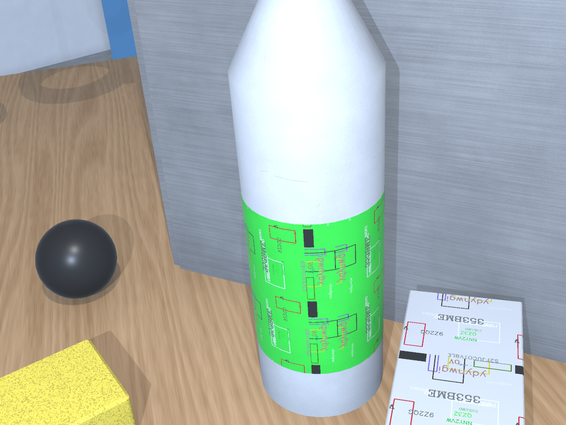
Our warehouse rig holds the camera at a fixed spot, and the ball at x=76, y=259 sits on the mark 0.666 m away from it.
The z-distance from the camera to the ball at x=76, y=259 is 0.666 m.
